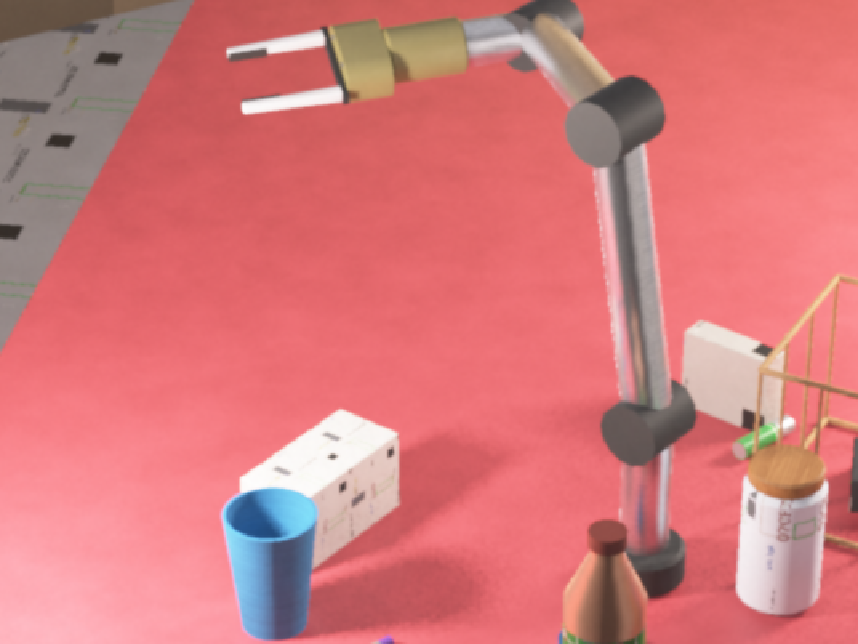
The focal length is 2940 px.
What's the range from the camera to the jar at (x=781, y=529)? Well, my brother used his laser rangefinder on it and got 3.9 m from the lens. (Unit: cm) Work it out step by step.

Depth ≈ 390.0 cm (as stated)
Answer: 390.0 cm
